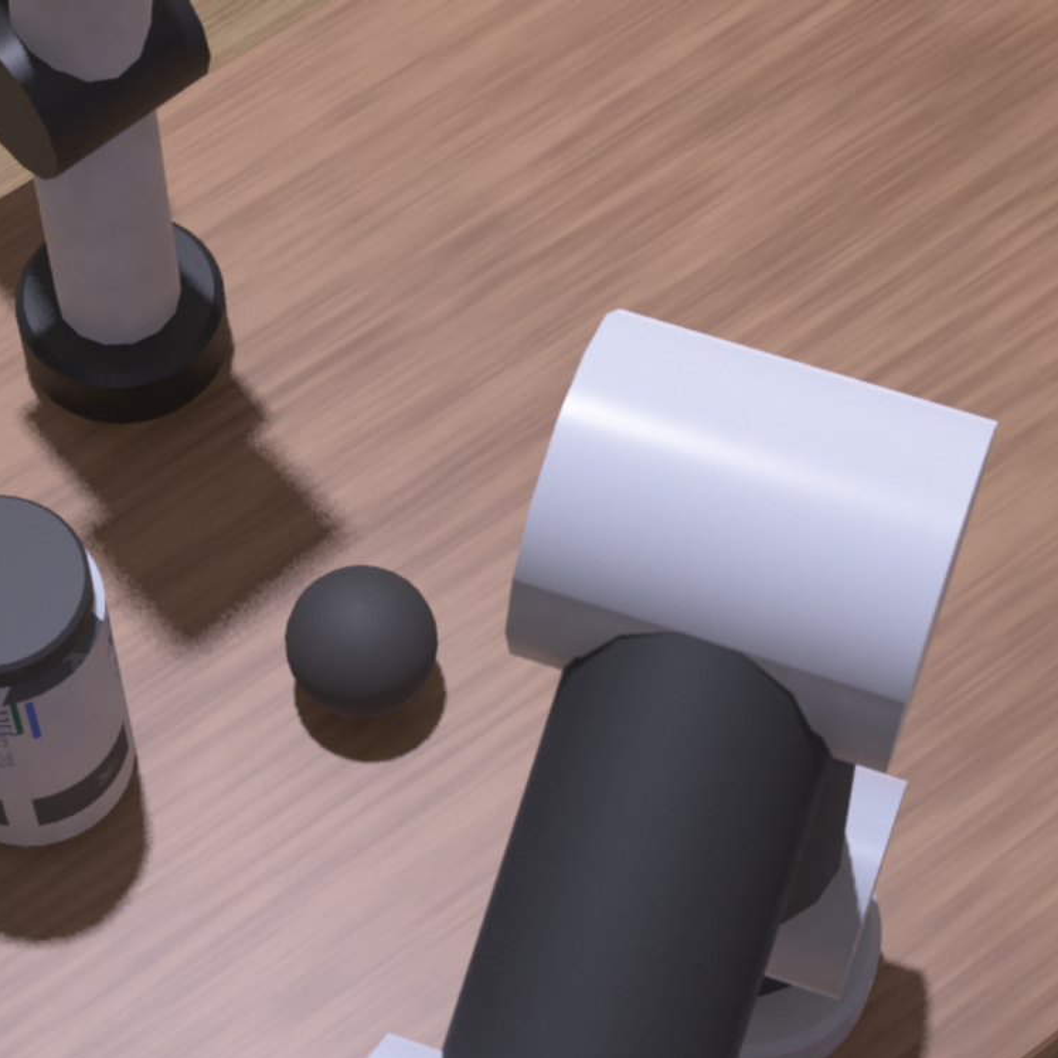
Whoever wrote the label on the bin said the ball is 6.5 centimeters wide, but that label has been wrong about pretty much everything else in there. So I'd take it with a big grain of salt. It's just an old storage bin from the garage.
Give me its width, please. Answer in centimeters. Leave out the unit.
5.5
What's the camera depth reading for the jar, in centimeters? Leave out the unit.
107.6
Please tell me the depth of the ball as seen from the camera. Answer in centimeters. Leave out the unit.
117.7
